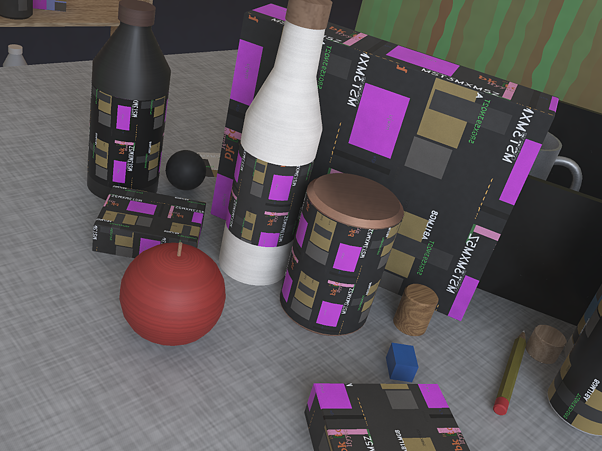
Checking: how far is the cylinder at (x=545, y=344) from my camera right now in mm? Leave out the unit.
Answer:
533
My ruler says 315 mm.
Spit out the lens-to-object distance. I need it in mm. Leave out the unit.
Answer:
315
